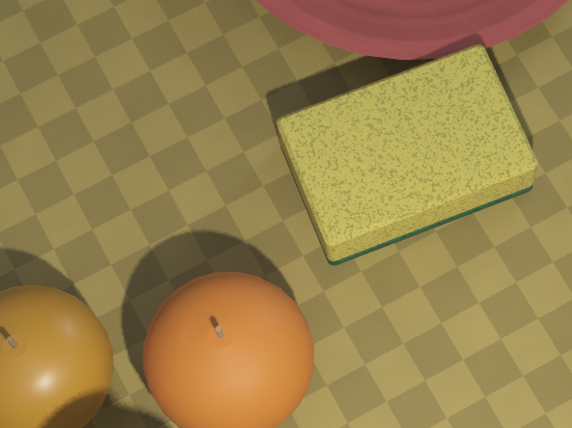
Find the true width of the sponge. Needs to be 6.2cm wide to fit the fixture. The physical width of the sponge comes out to 7.3cm.
